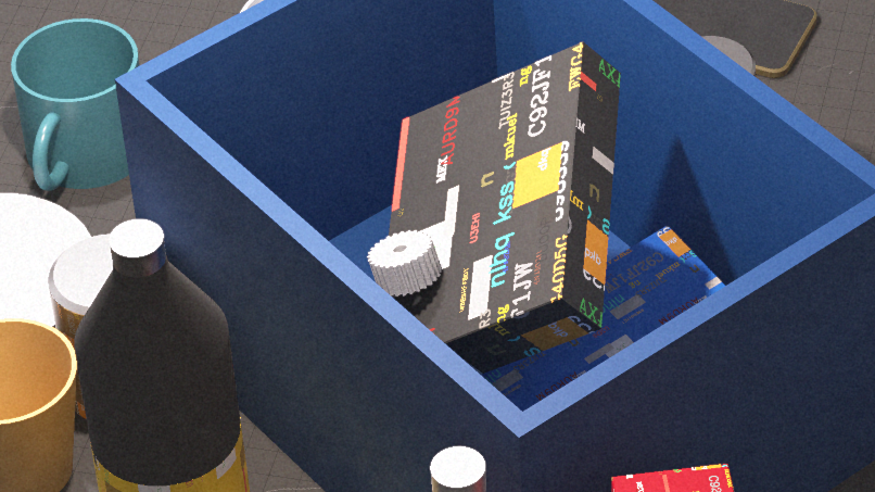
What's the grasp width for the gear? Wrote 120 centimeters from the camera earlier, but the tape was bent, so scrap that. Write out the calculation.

Distance: about 214.8 cm
Edges: (373, 273), (435, 253)
Size in pixels = sqrt((435 - 373)^2 + (273 - 253)^2) = 65 px
Focal length: about 3550 px
Real size = distance * size in pixels / focal length = 214.8 * 65 / 3550 = 3.9 cm
